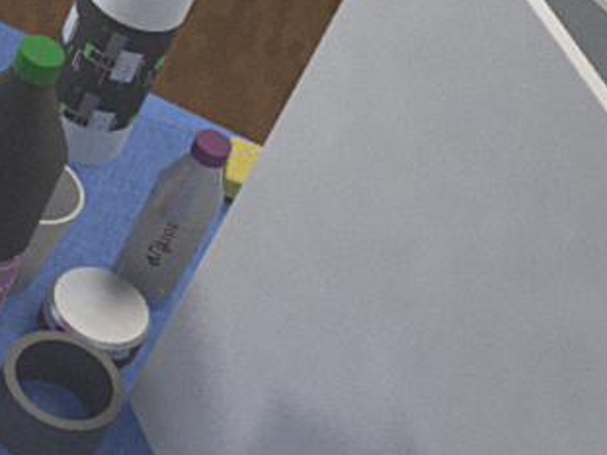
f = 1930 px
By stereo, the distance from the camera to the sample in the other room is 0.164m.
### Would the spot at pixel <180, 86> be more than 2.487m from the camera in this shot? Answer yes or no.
yes

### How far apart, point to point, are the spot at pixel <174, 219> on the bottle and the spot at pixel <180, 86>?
around 1.558m

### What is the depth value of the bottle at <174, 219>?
around 1.49m

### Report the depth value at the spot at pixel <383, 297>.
around 1.21m

